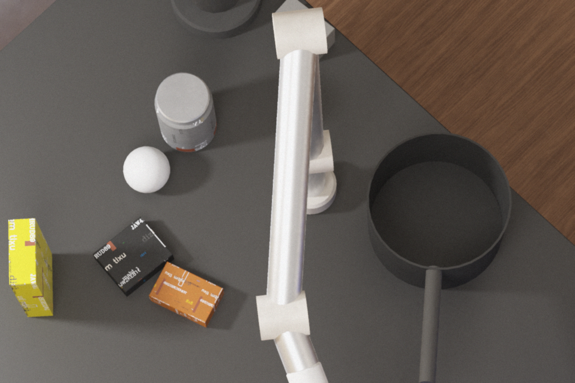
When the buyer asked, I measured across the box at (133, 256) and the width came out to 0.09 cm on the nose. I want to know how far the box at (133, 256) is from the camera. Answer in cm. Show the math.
0.09 cm can't be right, so I'll go by the picture.
Actual span ~ 8.8 cm
Edges: (109, 276), (158, 237)
Span in the image = sqrt((158 - 109)**2 + (276 - 237)**2) = 63 px
Focal length ~ 2130 px
Depth = focal length * actual span / span in the image = 2130 * 8.8 / 63 = 297.5 cm
